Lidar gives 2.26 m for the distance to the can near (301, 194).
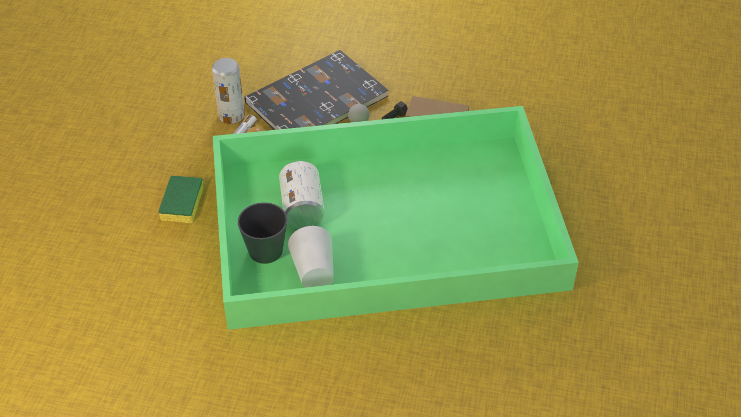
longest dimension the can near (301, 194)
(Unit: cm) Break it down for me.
Depth = 226.0 cm (given)
Endpoints: (296, 161), (306, 226)
Apparent span = √((306 - 296)² + (226 - 161)²) = 66 px
Focal length ≈ 1080 px
Real span = depth × apparent span / focal length = 226.0 × 66 / 1080 = 13.8 cm
